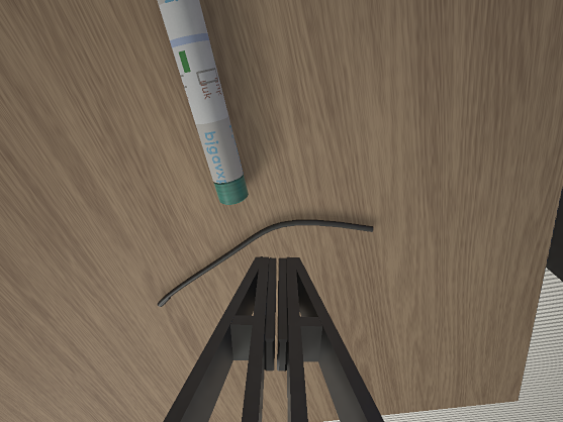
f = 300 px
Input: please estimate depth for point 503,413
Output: 1614 millimeters
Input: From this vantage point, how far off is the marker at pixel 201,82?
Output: 135 millimeters
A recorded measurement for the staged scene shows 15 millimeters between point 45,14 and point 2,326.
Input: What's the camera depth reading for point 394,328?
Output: 229 millimeters
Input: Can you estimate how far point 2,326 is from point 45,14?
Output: Roughly 240 millimeters. The 15 millimeters figure must have the wrong number or unit.
